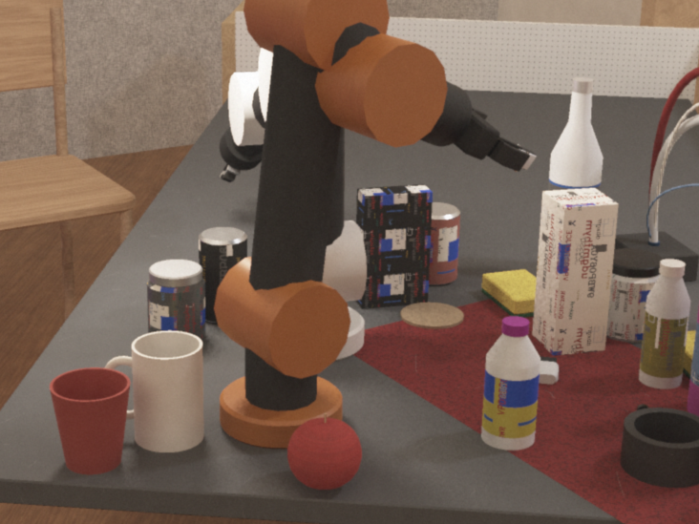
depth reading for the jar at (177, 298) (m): 1.79
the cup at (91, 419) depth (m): 1.47
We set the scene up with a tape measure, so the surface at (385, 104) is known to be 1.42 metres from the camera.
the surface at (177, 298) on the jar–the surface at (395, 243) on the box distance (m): 0.33
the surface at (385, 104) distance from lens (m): 1.42
